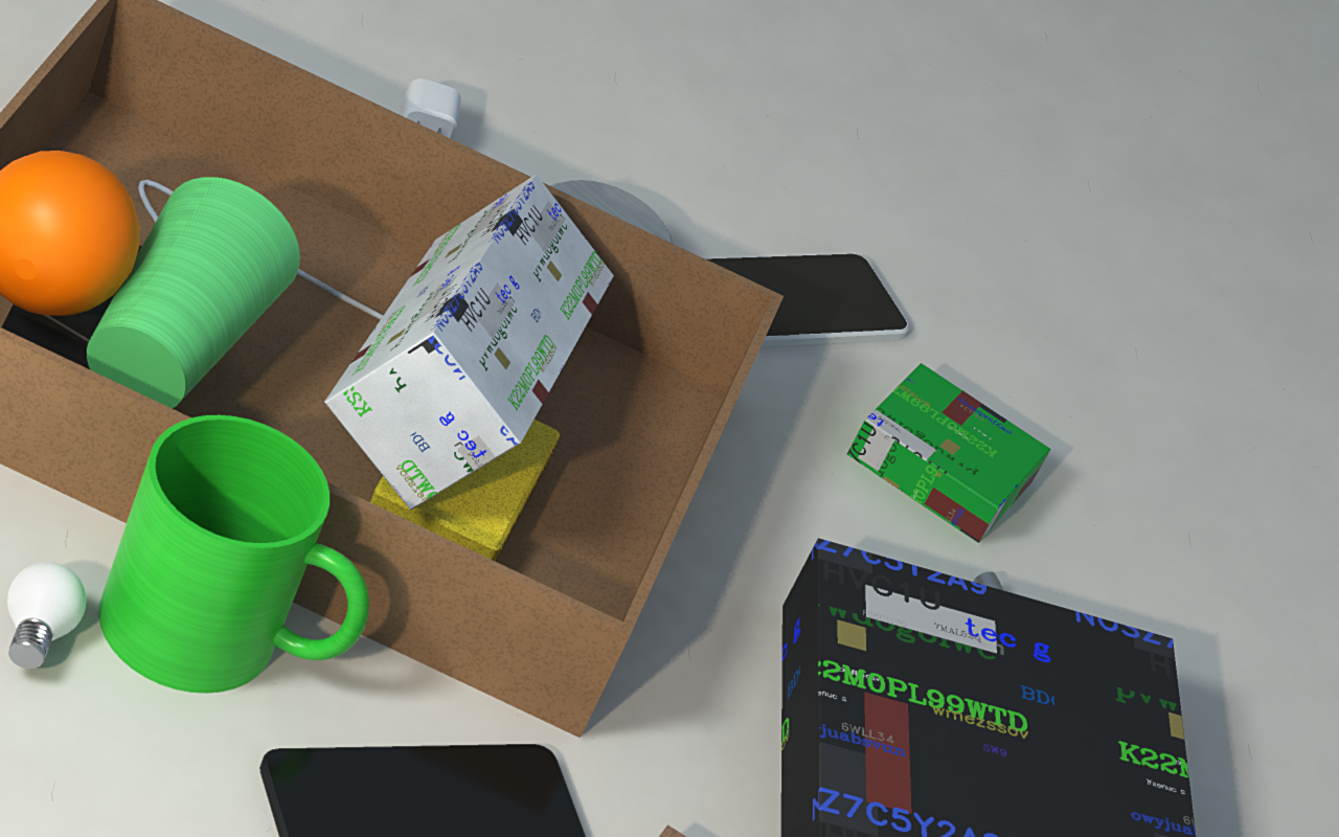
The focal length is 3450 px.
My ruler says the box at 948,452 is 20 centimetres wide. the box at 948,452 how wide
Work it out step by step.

Real size ≈ 20.0 cm (given)
So the width is 20.0 cm.
